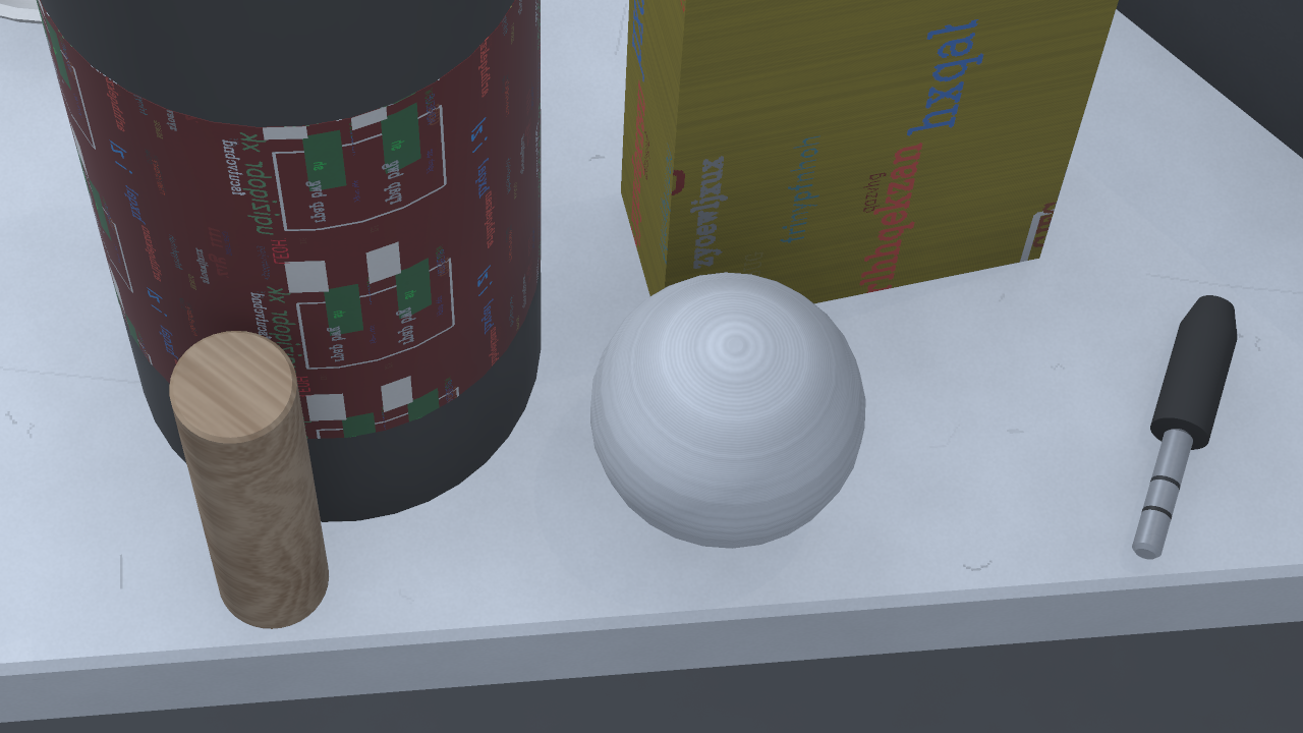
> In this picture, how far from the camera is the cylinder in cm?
52.8
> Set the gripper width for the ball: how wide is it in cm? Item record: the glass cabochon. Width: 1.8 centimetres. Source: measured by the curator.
5.5
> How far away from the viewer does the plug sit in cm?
60.9
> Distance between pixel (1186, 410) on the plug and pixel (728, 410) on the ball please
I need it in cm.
11.1
